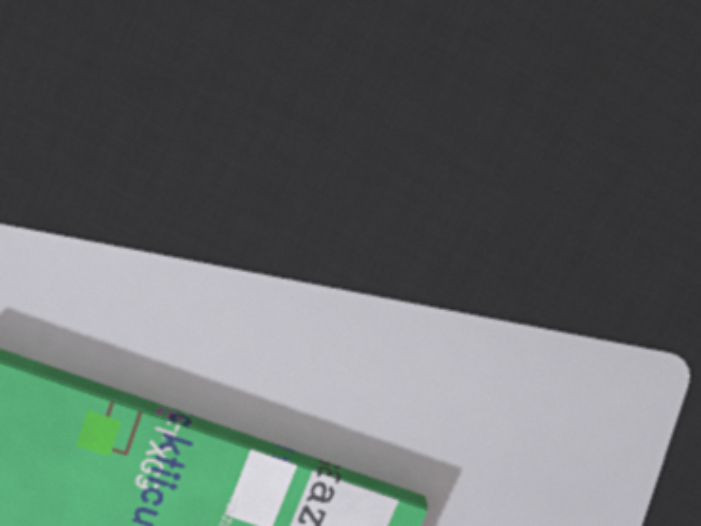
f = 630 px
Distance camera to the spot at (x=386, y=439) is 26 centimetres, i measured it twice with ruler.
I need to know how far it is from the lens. 26 centimetres
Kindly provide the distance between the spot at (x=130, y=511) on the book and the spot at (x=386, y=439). 11 centimetres
